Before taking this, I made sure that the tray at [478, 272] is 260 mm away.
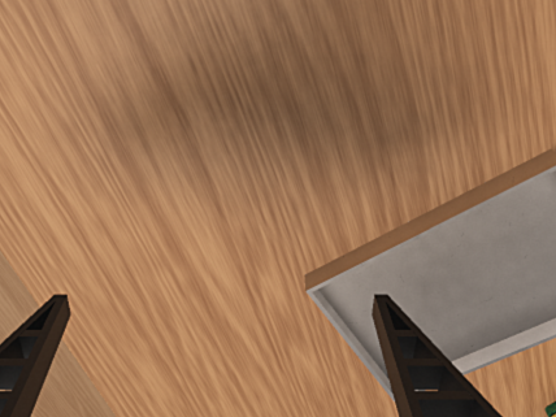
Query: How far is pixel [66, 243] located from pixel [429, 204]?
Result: 155 mm
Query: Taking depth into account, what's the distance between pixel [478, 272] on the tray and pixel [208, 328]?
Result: 125 mm
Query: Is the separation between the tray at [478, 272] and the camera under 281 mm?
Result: yes
